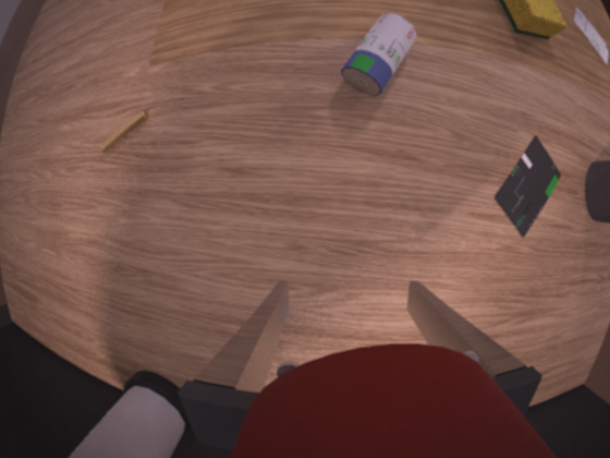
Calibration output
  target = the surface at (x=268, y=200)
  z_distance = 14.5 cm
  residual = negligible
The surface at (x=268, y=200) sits 14.5 cm from the camera.
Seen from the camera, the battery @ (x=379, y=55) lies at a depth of 10.8 cm.
